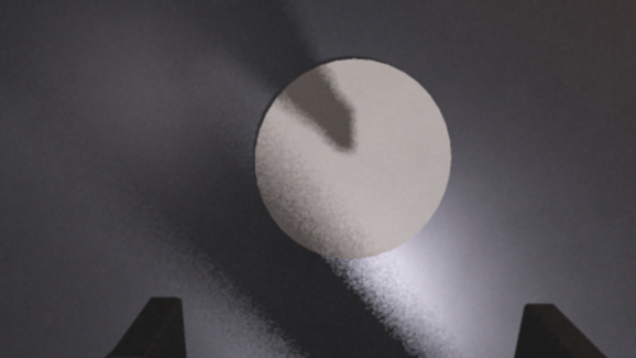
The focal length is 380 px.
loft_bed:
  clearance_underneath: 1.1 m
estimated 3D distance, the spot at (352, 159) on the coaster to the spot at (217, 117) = 0.067 m.
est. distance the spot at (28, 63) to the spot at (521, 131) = 0.234 m.
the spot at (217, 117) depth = 0.179 m.
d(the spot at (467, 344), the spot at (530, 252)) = 0.061 m.
